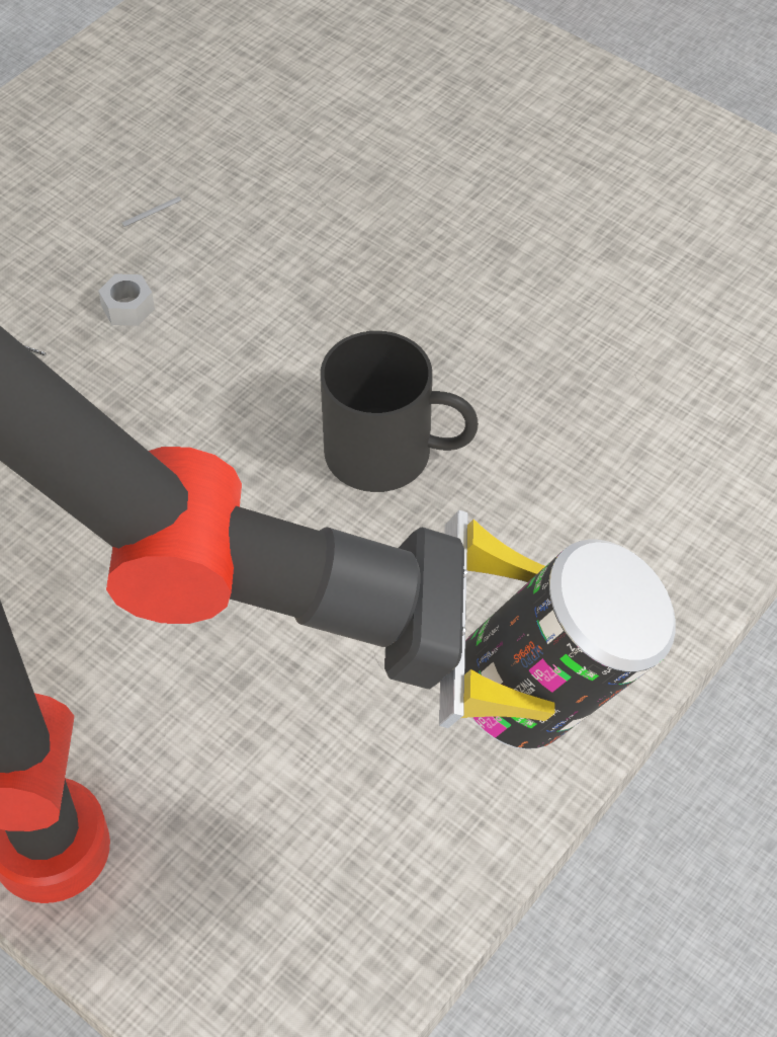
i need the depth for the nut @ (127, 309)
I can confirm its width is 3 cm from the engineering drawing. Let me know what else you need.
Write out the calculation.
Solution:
Physical size = 3.0 cm (given)
Edges: (101, 304), (152, 295)
Size in pixels = √((152 - 101)² + (304 - 295)²) = 52 px
Focal length ≈ 1670 px
Distance from the camera = focal length · physical size / size in pixels = 1670 · 3.0 / 52 = 96.3 cm
